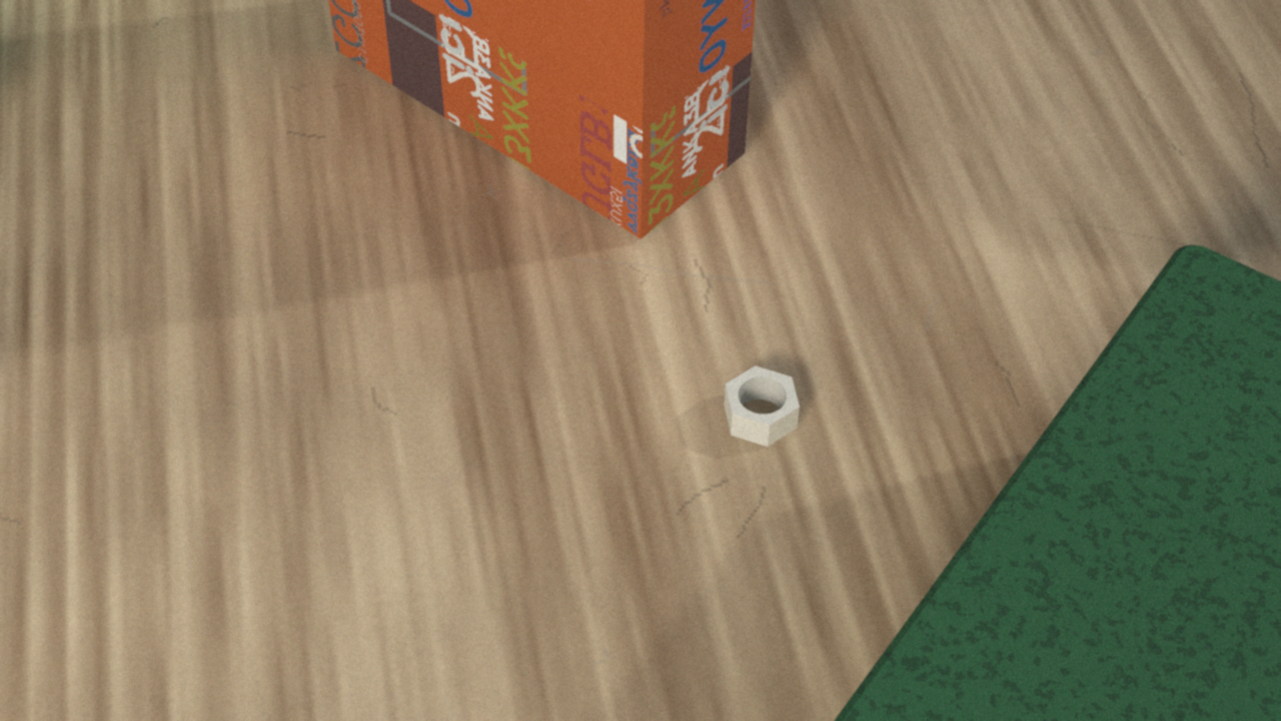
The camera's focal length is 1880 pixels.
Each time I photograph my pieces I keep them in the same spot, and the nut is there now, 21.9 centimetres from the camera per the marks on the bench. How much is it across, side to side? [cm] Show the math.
Depth ≈ 21.9 cm, as given
Edges: (724, 395), (798, 417)
Span in the image = √((798 - 724)² + (417 - 395)²) = 77 px
Physical span = depth × span in the image / focal length = 21.9 × 77 / 1880 = 0.9 cm
